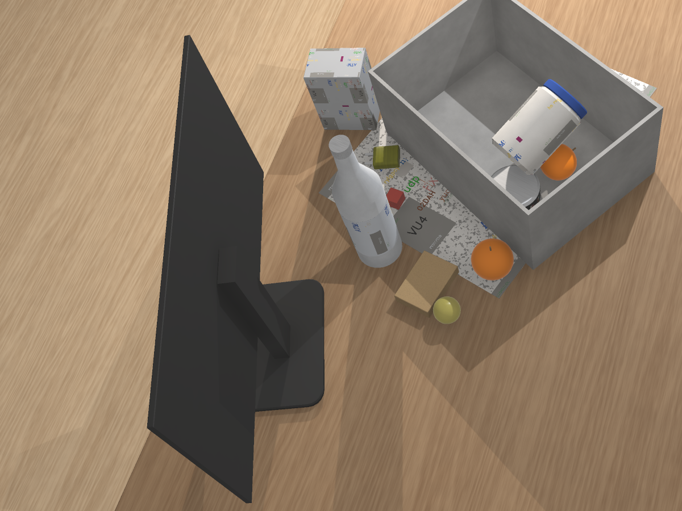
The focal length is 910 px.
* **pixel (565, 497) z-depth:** 1.25 m
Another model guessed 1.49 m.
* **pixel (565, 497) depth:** 1.25 m
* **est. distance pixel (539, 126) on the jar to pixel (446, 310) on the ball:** 0.31 m
